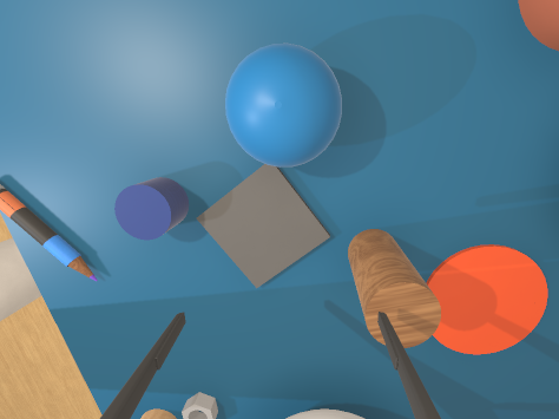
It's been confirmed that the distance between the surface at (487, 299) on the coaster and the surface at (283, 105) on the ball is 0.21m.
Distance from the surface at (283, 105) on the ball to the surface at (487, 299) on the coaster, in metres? According to the information above, 0.21m.
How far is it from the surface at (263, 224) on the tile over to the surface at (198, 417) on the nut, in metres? 0.19m
